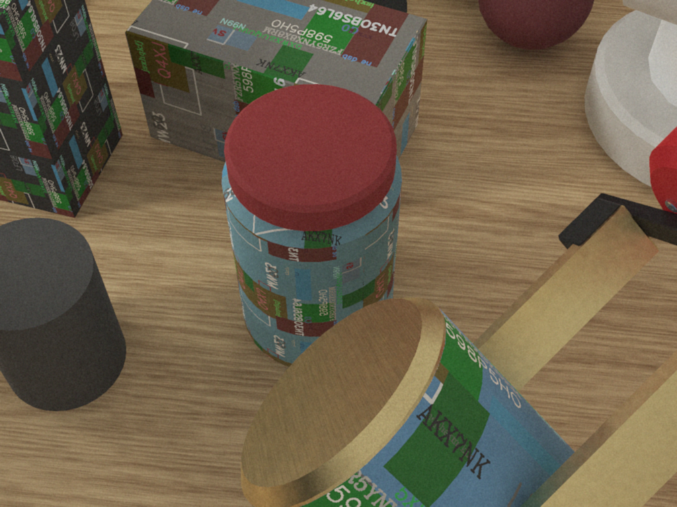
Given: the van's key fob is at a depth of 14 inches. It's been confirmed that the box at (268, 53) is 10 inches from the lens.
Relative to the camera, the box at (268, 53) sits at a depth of 10 inches.
